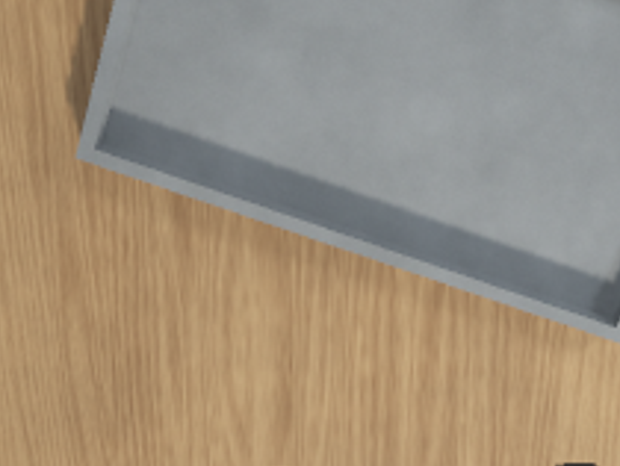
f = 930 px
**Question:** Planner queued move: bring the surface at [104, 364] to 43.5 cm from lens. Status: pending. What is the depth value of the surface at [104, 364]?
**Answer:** 48 cm.

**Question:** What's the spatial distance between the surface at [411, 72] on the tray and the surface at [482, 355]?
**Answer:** 14.6 cm.

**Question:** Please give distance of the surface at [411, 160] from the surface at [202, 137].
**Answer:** 9.4 cm.

